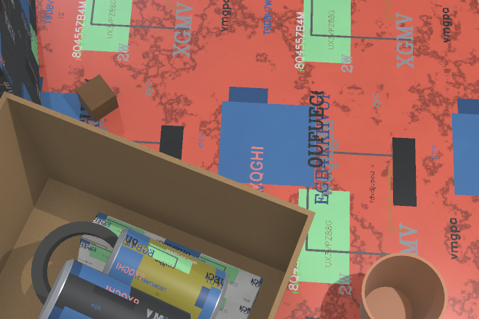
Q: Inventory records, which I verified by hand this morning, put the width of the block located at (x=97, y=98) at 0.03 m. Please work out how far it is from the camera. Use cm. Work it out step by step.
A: True span ≈ 3.0 cm (given)
Edges: (84, 107), (110, 89)
Span in the image = √((110 - 84)² + (107 - 89)²) = 32 px
Focal length ≈ 860 px
Depth = focal length · true span / span in the image = 860 · 3.0 / 32 = 80.6 cm
